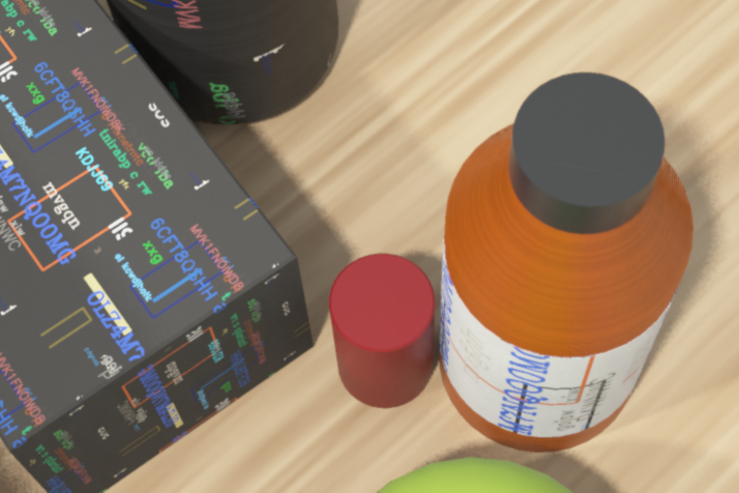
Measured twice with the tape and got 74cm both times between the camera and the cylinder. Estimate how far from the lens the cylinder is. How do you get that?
Distance = 74.0 cm, as given
So the depth is 74.0 cm.
